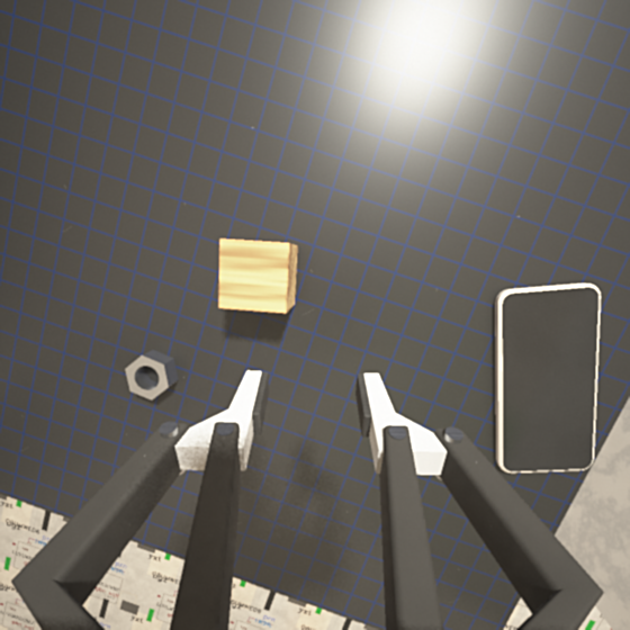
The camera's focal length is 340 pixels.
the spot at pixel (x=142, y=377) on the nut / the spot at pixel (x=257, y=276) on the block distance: 142mm
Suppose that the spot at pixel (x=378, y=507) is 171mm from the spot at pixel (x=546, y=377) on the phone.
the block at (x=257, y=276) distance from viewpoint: 220mm
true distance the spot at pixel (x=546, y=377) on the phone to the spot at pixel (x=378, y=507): 171mm
